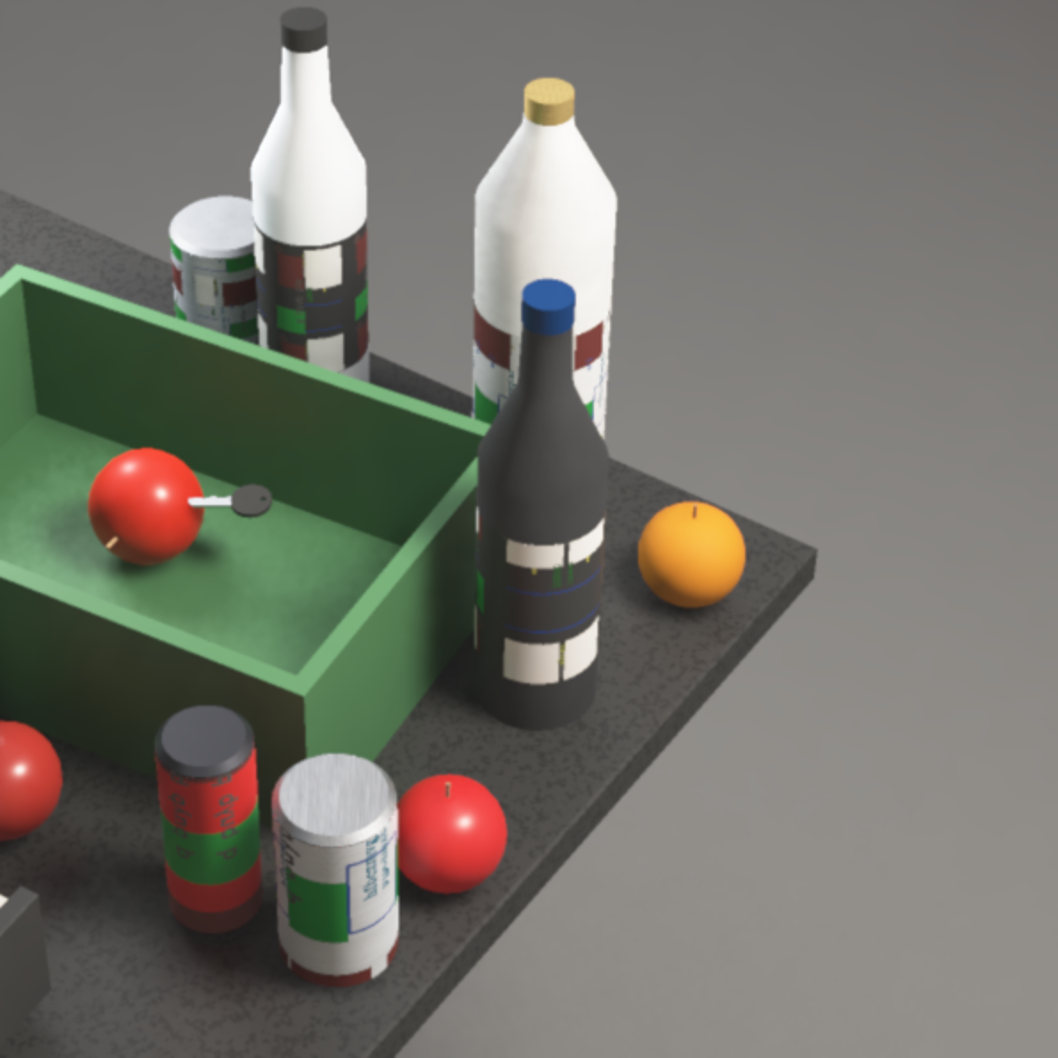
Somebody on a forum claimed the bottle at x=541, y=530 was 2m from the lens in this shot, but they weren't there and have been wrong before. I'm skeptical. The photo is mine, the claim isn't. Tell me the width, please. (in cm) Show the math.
Distance from the camera ≈ 148.1 cm
Edges: (476, 503), (604, 506)
Apparent size = √((604 − 476)² + (506 − 503)²) = 128 px
Focal length ≈ 2580 px
Real size = distance from the camera × apparent size ÷ focal length = 148.1 × 128 ÷ 2580 = 7.3 cm
